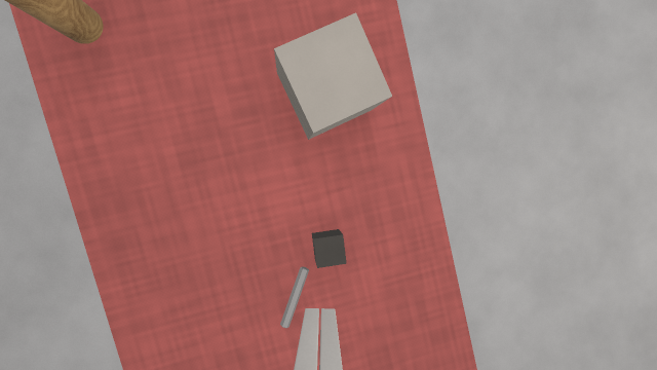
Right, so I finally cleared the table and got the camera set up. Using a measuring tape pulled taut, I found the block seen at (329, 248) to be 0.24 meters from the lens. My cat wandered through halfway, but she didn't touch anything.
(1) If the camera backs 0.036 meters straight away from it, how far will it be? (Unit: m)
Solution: 0.276
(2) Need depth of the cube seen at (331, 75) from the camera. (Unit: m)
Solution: 0.202
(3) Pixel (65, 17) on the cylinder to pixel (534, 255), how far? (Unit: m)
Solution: 0.371
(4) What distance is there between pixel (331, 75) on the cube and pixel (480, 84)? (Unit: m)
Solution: 0.137
